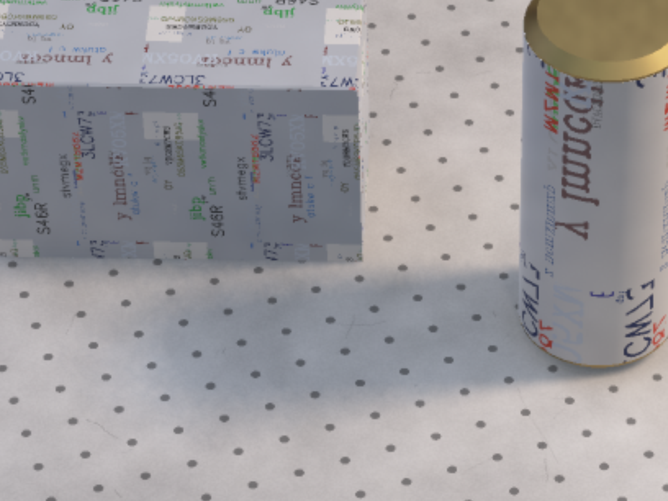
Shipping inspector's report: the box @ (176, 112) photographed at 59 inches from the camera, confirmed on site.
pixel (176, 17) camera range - 59.9 inches
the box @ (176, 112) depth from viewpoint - 59 inches
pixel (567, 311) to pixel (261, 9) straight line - 7.5 inches
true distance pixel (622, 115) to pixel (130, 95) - 8.9 inches
